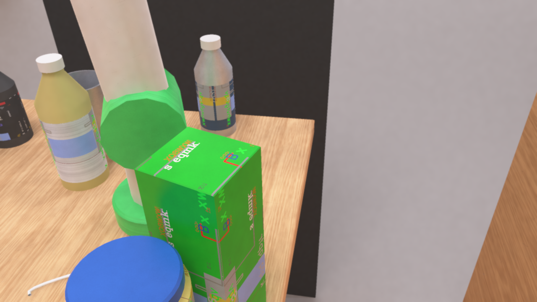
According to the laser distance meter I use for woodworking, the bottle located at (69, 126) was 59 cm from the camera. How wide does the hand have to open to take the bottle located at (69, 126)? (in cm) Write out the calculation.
Distance from the camera = 59.0 cm, as given
Edge pixels: (43, 130), (93, 113)
Apparent size = sqrt((93 - 43)^2 + (130 - 113)^2) = 53 px
Focal length ≈ 450 px
Real size = distance from the camera * apparent size / focal length = 59.0 * 53 / 450 = 6.9 cm
